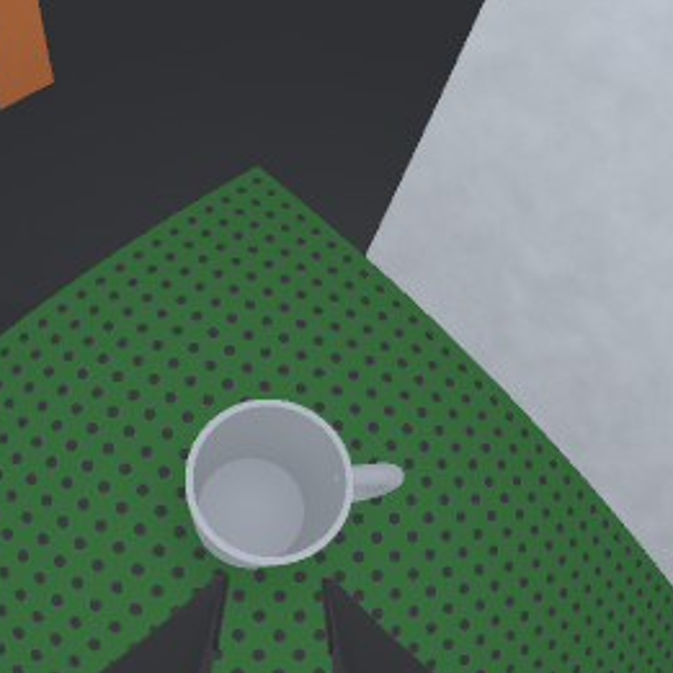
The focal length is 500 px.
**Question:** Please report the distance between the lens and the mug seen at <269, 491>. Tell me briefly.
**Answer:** The depth of the mug seen at <269, 491> is 10.9 inches.

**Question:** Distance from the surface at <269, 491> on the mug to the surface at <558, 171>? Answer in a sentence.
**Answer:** In the real scene, the surface at <269, 491> on the mug and the surface at <558, 171> are separated by 20.2 inches, point to point.

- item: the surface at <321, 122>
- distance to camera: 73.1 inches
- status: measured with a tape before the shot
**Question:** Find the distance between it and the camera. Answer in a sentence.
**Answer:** The distance from the camera to the surface at <321, 122> is 73.1 inches.

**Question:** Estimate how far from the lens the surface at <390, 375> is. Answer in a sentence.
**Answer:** Measured from the camera, the surface at <390, 375> is 13.1 inches away.

